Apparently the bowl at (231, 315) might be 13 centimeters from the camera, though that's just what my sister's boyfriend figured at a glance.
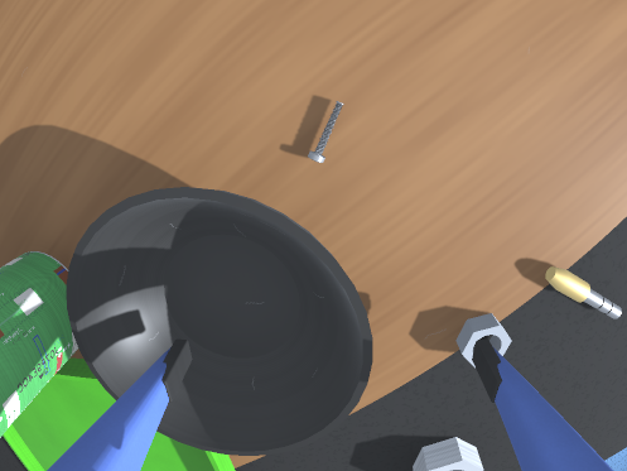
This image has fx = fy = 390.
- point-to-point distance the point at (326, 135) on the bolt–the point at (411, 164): 3 centimeters.
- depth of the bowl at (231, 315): 15 centimeters.
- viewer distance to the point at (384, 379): 16 centimeters.
